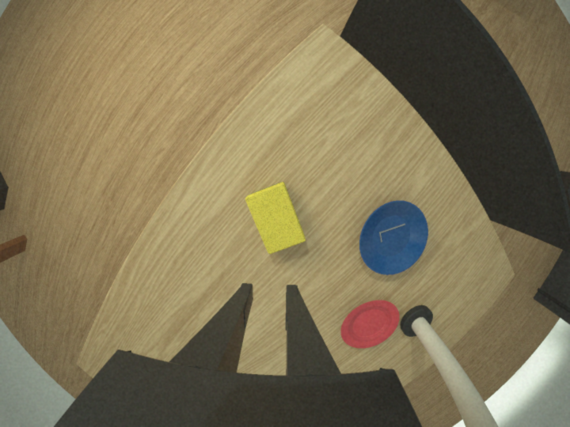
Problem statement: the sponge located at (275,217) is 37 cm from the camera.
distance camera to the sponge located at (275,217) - 37 cm
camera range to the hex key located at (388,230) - 40 cm
